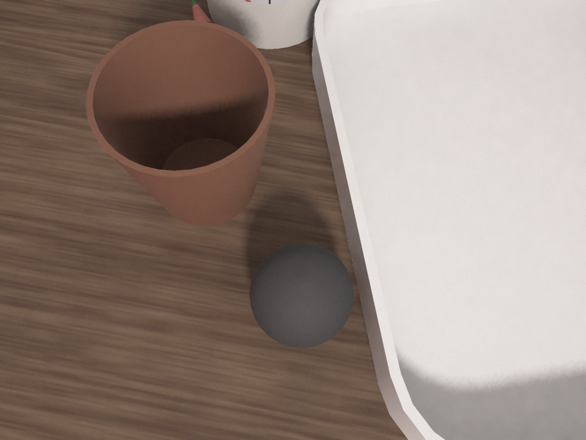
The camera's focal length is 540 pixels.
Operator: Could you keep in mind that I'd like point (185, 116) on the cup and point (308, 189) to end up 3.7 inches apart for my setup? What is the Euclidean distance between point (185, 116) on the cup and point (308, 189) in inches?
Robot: 3.3 inches
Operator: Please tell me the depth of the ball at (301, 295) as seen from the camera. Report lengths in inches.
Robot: 9.7 inches
